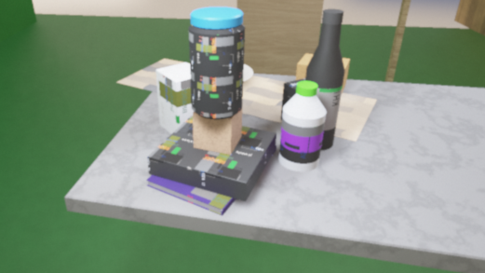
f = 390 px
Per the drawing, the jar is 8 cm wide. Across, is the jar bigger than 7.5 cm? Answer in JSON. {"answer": true}
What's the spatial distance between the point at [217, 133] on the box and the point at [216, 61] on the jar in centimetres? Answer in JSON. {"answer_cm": 13.2}
